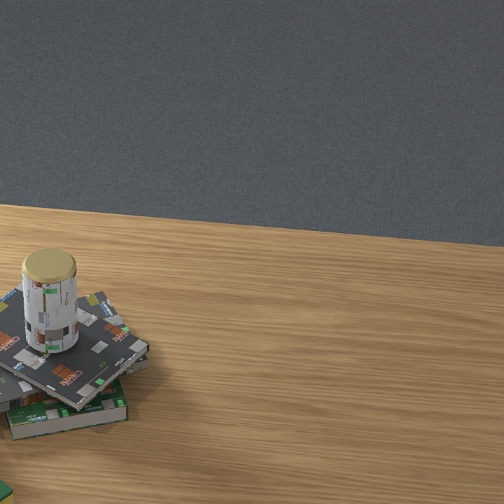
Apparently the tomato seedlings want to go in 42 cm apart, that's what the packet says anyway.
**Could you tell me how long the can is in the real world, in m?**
0.13

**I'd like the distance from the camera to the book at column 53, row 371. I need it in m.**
2.14

